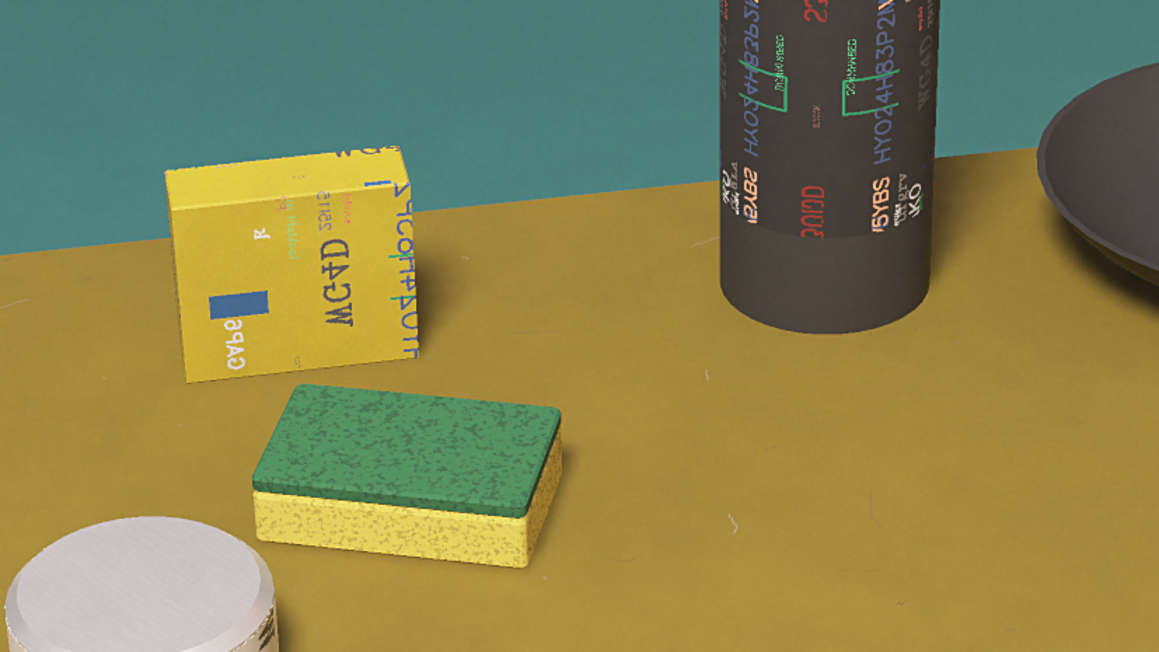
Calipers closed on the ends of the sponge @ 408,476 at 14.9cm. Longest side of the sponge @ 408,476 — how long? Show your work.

Physical size = 14.9 cm (your figure)
So the length is 14.9 cm.
